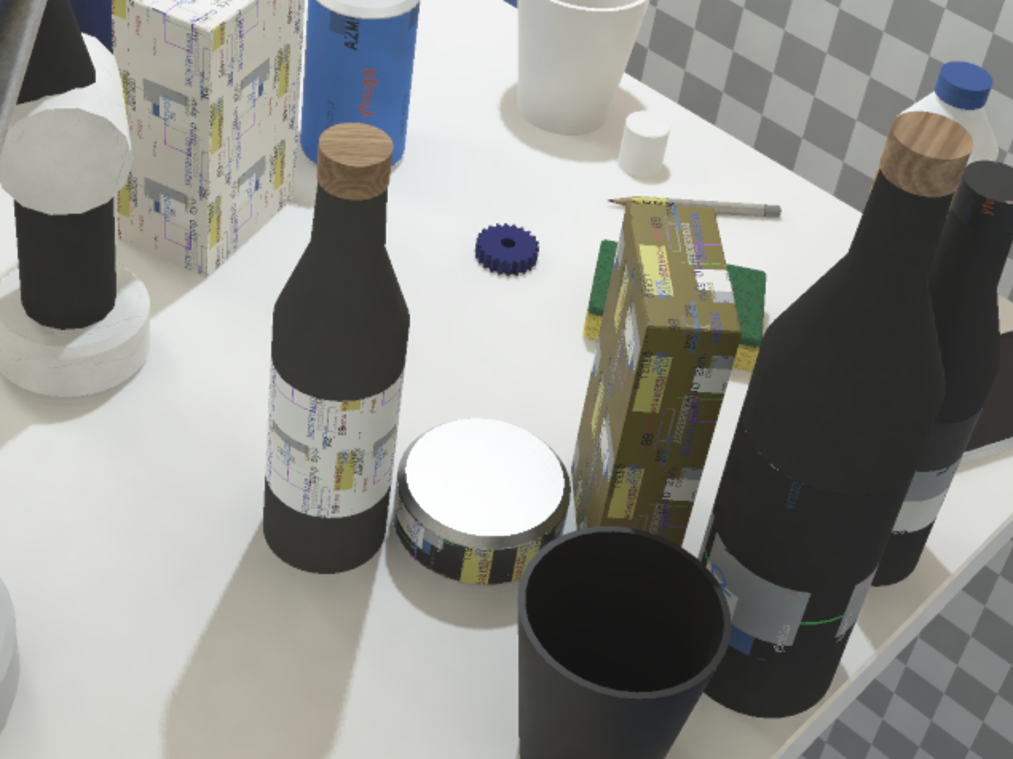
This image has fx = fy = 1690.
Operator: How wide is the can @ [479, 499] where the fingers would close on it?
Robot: Approximately 82 millimetres.
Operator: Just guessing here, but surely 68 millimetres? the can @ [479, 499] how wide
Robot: Approximately 82 millimetres.
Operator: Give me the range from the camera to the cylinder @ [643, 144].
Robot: Looks like 1069 millimetres.
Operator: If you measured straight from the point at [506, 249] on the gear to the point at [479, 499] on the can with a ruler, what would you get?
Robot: Around 224 millimetres, point to point.
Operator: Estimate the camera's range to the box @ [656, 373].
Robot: Depth: 721 millimetres.
